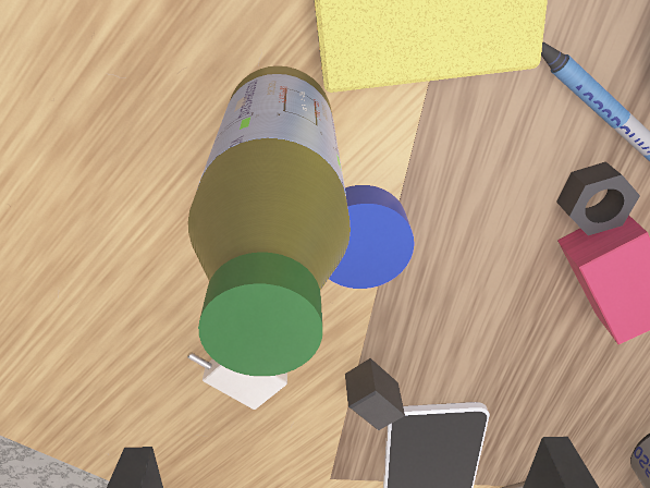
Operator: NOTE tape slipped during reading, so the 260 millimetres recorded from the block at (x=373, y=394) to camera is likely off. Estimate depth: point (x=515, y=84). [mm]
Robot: 250
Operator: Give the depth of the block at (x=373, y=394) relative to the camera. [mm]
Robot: 320
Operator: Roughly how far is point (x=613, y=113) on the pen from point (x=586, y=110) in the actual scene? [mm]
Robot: 13
